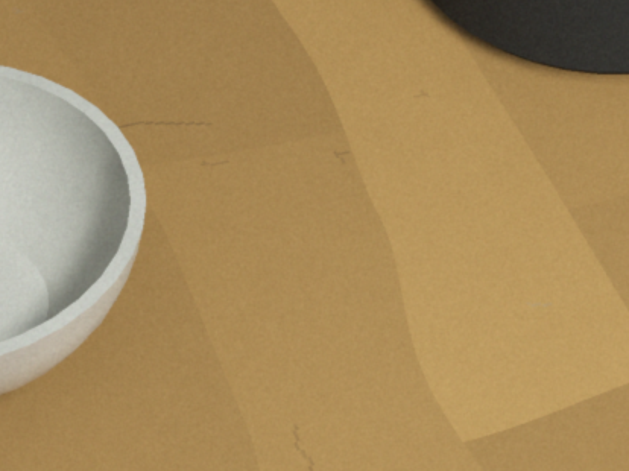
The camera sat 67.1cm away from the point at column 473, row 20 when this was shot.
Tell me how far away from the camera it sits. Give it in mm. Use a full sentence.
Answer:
The range from the camera to the point at column 473, row 20 is 671 millimetres.
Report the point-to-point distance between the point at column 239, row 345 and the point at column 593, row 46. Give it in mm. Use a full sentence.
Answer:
Taking depth into account, the point at column 239, row 345 and the point at column 593, row 46 are 162 millimetres apart.
